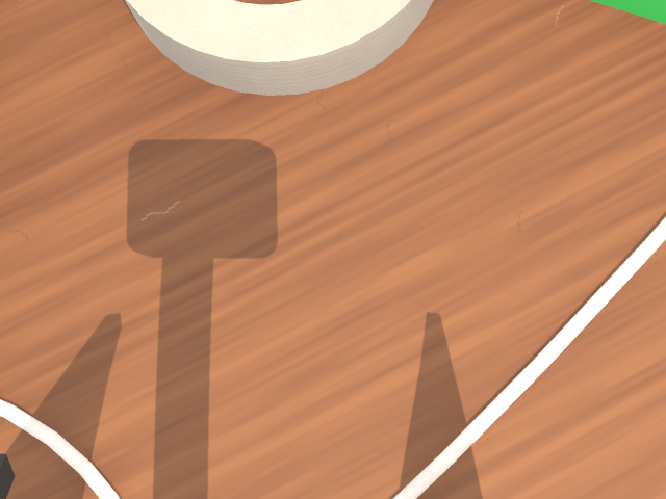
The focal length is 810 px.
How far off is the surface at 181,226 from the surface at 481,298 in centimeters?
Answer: 9.9 centimeters
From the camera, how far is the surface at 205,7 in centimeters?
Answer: 25.3 centimeters
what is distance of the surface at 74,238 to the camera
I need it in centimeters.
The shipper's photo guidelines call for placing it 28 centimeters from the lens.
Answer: 26.3 centimeters
